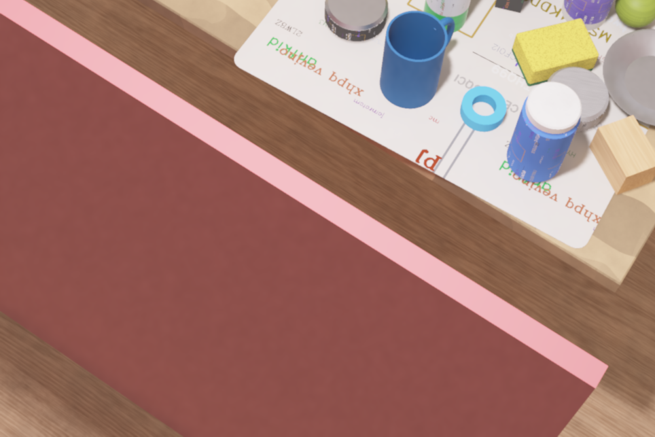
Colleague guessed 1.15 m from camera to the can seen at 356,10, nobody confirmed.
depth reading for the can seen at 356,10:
1.53 m
